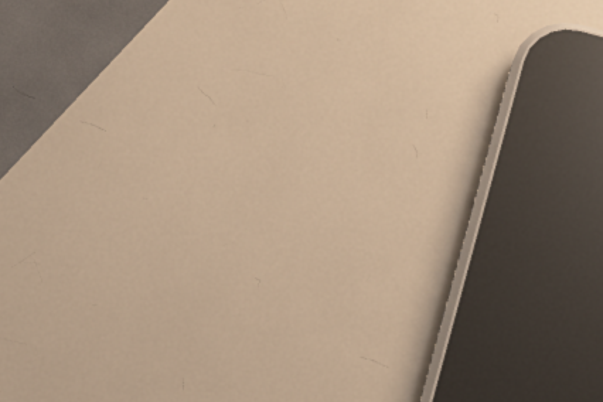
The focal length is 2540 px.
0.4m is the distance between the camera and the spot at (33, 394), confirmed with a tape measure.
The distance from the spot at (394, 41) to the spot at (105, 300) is 0.065m.
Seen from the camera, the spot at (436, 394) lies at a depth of 0.395m.
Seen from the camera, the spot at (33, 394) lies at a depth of 0.4m.
